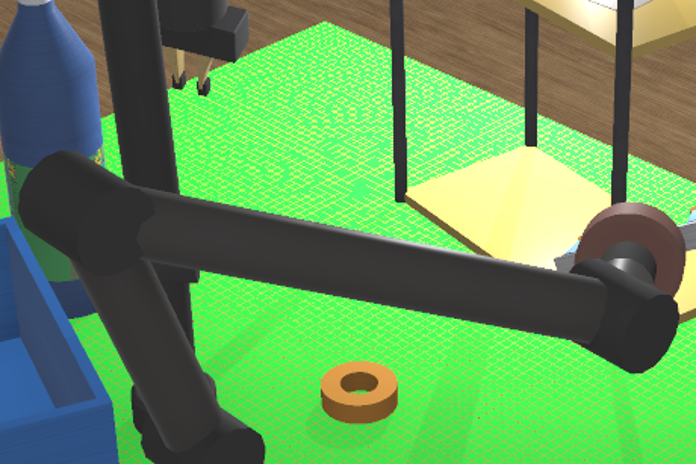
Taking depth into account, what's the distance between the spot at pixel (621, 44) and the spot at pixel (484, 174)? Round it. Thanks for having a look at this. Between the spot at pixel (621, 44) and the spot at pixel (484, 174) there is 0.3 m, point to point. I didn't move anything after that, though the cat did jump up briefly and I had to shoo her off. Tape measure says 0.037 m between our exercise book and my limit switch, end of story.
0.3 m.
